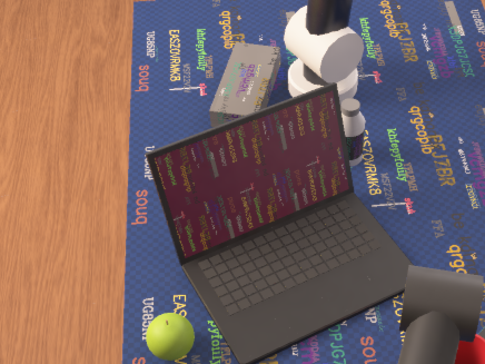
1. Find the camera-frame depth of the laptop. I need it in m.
1.3m.
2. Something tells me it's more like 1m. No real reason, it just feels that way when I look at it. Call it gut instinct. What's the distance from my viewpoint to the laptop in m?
1.3m.
